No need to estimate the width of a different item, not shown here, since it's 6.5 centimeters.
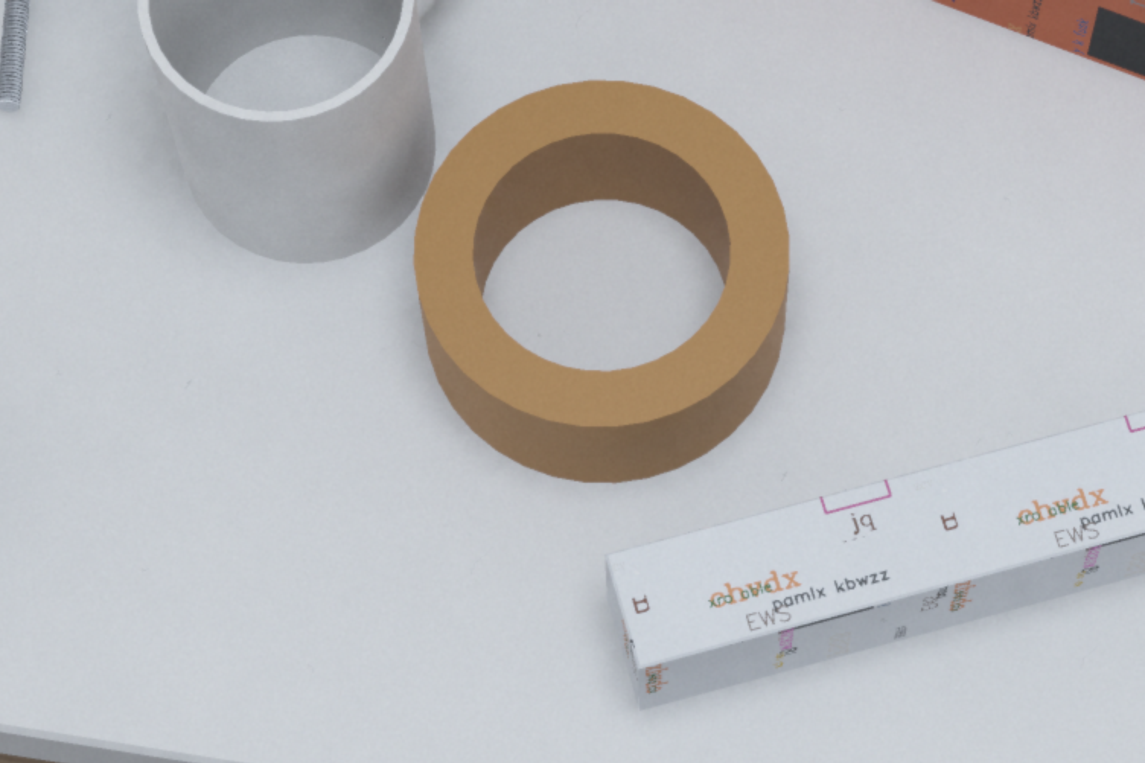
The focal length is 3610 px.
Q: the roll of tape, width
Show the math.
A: Depth ≈ 106.0 cm
Edges: (416, 281), (787, 281)
Size in the image = 787 - 416 = 371 px
Actual size = depth × size in the image / focal length = 106.0 × 371 / 3610 = 10.9 cm
